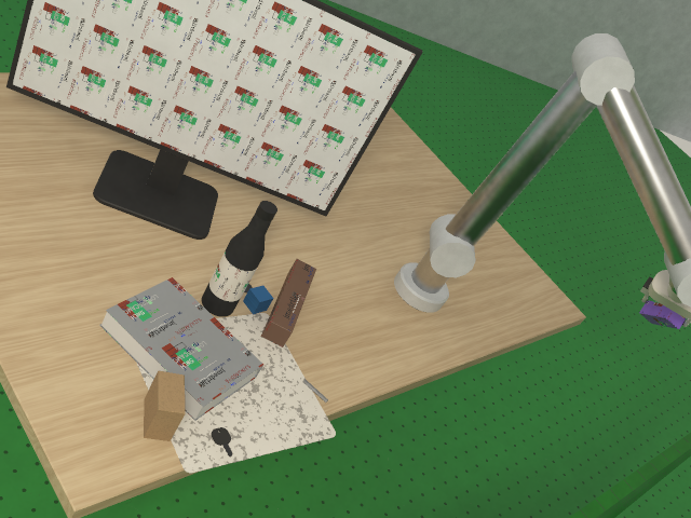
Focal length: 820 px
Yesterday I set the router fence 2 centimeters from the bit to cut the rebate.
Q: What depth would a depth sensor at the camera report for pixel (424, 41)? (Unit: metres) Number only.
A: 4.562
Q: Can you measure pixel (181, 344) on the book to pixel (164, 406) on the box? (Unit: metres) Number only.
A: 0.156
